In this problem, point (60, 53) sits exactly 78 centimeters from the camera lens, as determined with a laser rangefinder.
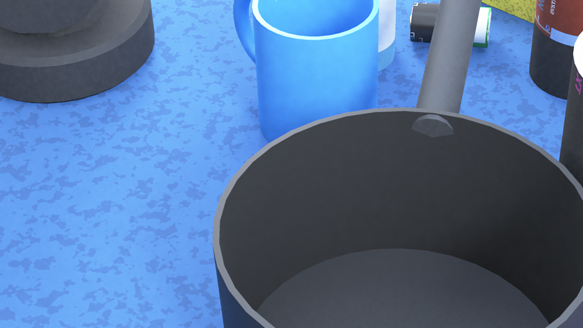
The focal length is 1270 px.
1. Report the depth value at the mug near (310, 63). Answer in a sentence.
The mug near (310, 63) is at a depth of 70.6 centimeters.
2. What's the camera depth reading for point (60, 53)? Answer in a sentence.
The camera is separated from point (60, 53) by 78 centimeters.
